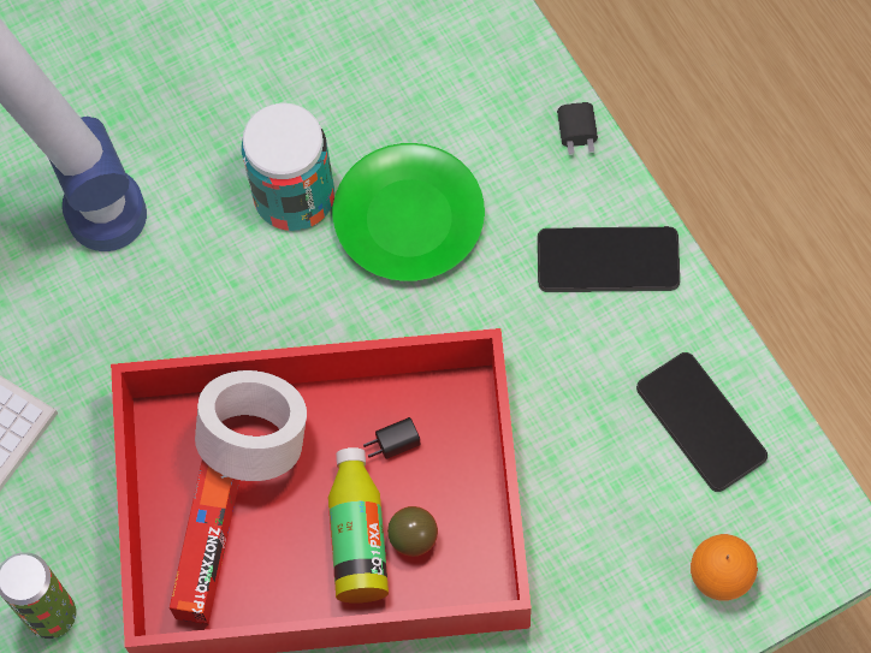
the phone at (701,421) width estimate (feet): 0.2
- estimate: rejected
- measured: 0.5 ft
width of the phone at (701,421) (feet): 0.5
